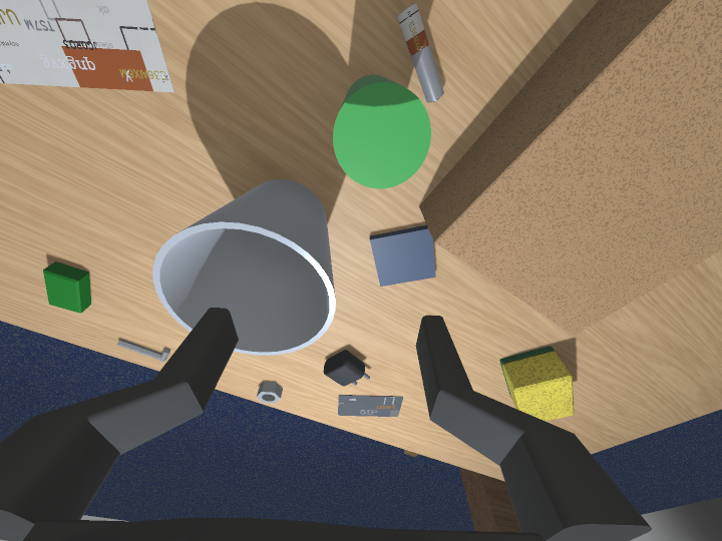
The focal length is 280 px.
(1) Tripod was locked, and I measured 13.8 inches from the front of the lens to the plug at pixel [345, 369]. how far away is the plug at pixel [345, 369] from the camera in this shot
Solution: 13.8 inches
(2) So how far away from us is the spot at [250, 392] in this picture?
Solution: 16.9 inches
